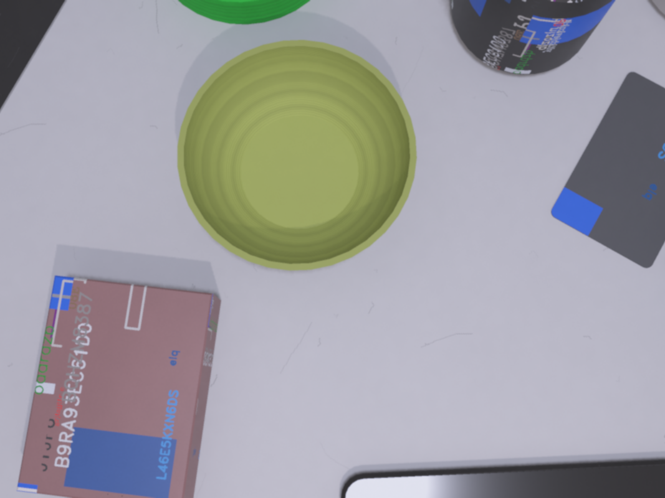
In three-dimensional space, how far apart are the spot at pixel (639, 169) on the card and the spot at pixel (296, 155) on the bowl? About 6.6in.
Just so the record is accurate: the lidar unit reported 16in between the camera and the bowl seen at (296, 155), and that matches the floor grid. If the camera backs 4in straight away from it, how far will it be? 20in.
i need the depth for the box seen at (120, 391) About 14.2in.
